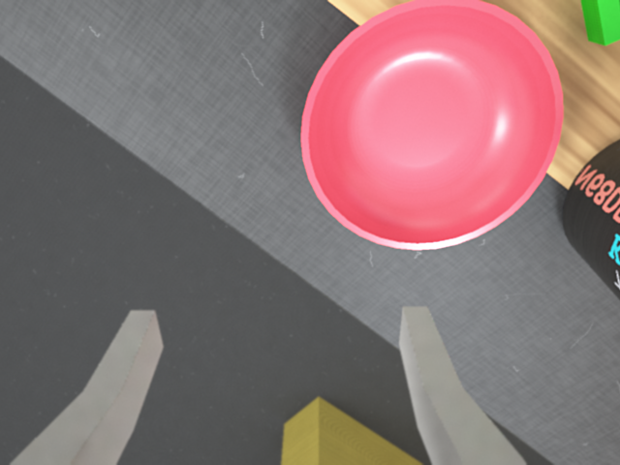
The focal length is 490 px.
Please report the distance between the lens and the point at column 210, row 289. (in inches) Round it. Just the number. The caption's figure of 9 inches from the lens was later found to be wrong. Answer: 52
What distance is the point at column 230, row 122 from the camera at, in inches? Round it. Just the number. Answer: 9
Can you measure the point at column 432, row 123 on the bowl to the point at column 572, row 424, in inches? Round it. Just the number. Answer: 9
